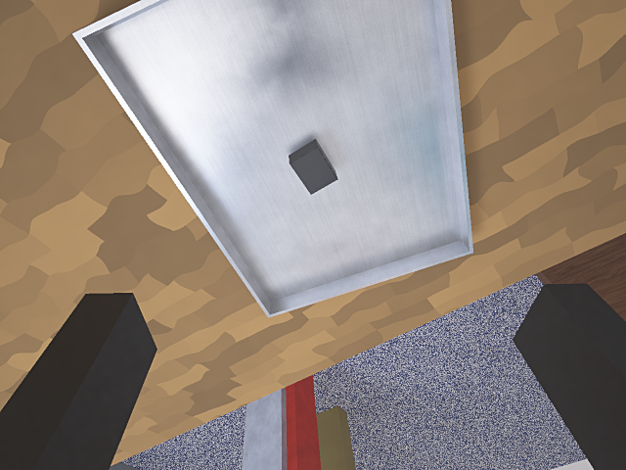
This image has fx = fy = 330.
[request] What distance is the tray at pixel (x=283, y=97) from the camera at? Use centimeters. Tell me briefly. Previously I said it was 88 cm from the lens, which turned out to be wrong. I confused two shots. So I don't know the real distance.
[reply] I'd estimate 22.9 cm.
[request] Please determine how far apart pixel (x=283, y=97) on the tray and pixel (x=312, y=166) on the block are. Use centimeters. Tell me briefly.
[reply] 5.2 cm
